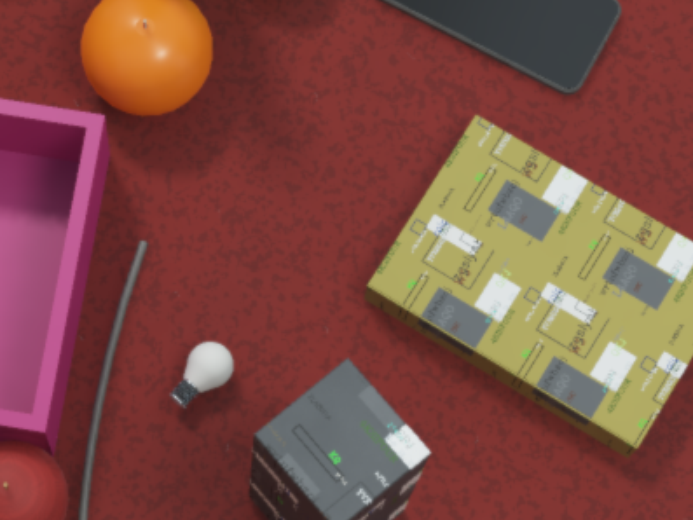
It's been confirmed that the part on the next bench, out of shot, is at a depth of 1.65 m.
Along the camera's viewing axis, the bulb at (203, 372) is 1.42 m out.
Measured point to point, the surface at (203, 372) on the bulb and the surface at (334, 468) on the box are 0.2 m apart.
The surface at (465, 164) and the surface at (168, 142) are 0.19 m apart.
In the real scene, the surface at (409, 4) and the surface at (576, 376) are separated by 0.27 m, point to point.
